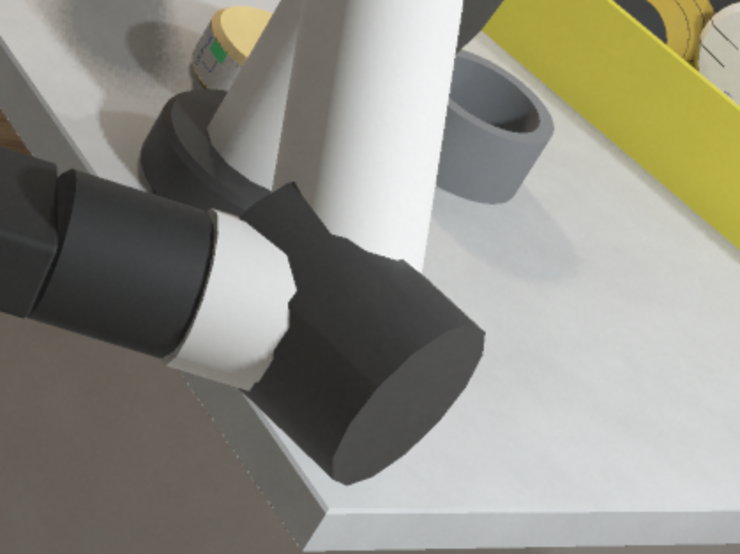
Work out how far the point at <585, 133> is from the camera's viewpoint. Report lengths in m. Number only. 2.14
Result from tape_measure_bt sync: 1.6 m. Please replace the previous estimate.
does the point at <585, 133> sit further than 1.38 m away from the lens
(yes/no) yes
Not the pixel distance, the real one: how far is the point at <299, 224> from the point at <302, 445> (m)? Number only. 0.07
